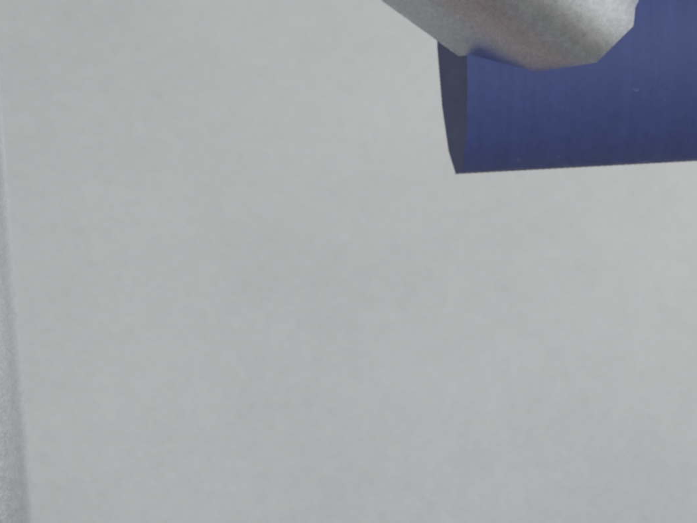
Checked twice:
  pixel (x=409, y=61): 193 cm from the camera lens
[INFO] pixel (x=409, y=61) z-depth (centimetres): 193
